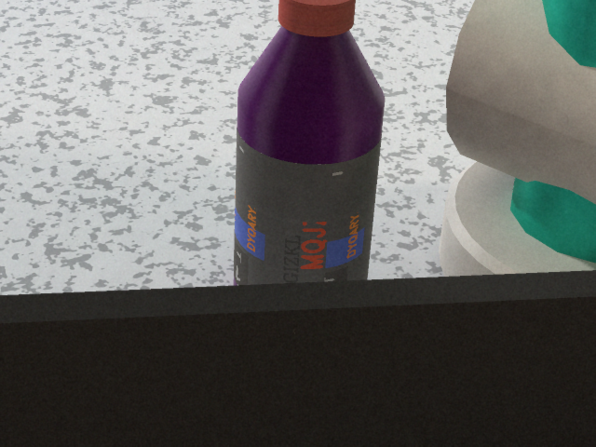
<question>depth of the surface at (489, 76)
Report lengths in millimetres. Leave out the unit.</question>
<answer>509</answer>
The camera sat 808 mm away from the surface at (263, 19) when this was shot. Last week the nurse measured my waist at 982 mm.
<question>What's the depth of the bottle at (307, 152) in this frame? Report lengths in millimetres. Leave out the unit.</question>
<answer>480</answer>
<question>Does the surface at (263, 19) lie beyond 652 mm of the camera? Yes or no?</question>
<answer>Yes</answer>
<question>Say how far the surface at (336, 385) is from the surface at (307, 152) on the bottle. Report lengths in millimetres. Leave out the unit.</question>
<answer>200</answer>
